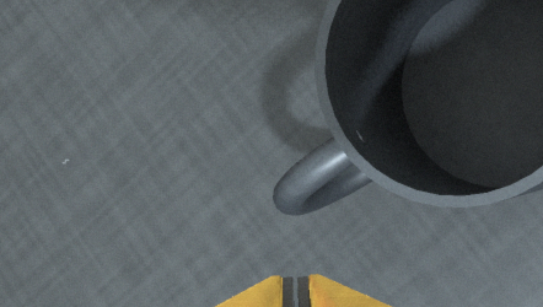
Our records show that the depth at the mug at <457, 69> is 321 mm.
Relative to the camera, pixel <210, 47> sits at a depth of 361 mm.
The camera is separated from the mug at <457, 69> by 321 mm.
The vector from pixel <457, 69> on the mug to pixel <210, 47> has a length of 99 mm.
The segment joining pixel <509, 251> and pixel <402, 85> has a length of 69 mm.
